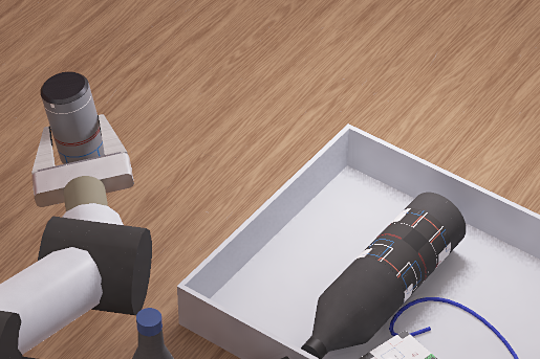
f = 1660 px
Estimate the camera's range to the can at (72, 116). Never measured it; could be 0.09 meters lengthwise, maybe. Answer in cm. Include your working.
True size ~ 11.9 cm
Opposite edges: (60, 74), (84, 159)
Size in the image = sqrt((84 - 60)**2 + (159 - 74)**2) = 88 px
Distance from the camera = focal length * true size / size in the image = 1660 * 11.9 / 88 = 224.5 cm
